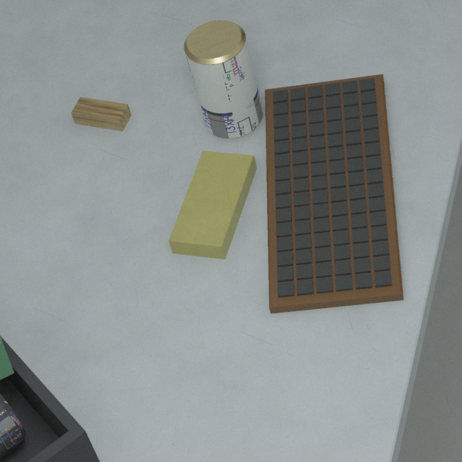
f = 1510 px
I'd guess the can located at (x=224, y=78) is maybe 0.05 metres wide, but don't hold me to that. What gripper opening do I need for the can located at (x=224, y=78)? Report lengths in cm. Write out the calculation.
Depth ≈ 159.3 cm
Edge pixels: (194, 86), (253, 72)
Span in the image = √((253 - 194)² + (86 - 72)²) = 61 px
Actual span = depth · span in the image / focal length = 159.3 · 61 / 1510 = 6.4 cm
